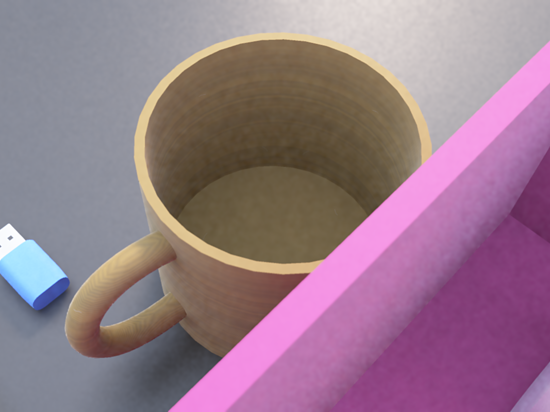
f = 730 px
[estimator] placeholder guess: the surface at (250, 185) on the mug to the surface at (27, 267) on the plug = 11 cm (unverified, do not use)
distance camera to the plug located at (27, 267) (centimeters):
26
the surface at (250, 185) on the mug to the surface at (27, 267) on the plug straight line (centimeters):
9
